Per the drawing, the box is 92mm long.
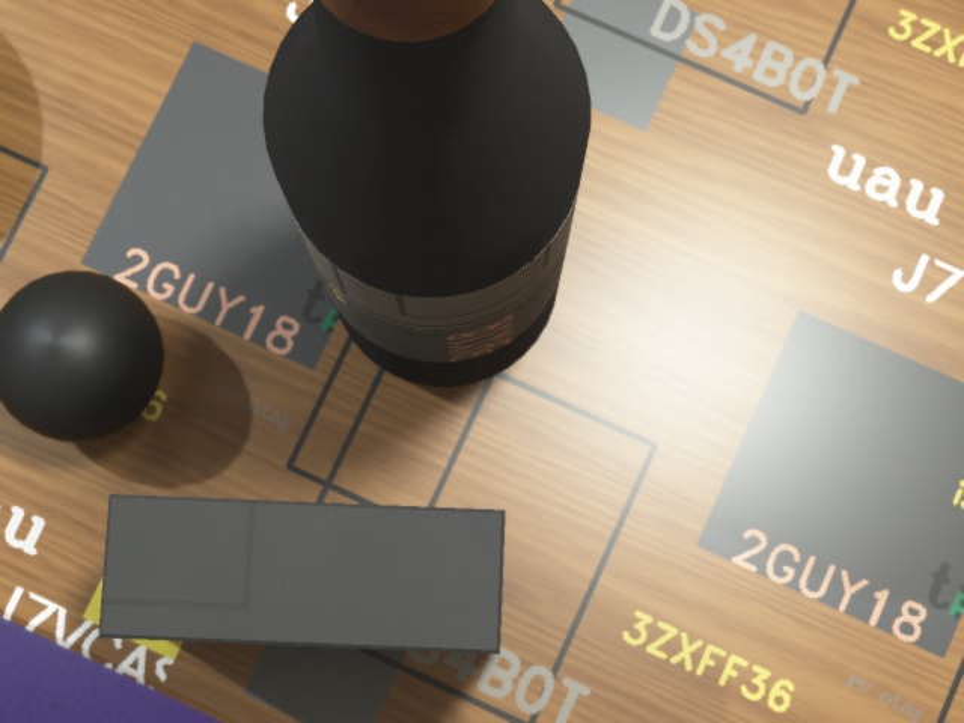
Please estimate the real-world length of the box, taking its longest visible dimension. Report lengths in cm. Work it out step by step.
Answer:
Actual size ≈ 9.2 cm (given)
No estimate is needed, so the answer is 9.2 cm.
